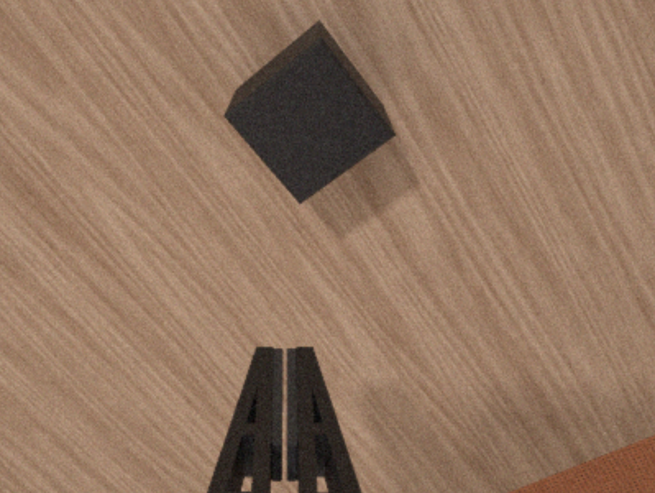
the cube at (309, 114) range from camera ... 16.1 cm
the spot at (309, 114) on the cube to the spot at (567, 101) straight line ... 8.8 cm
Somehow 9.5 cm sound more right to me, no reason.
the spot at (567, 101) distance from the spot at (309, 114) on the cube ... 8.8 cm
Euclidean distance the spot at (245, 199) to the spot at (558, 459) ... 17.5 cm
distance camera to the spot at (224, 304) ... 22.8 cm
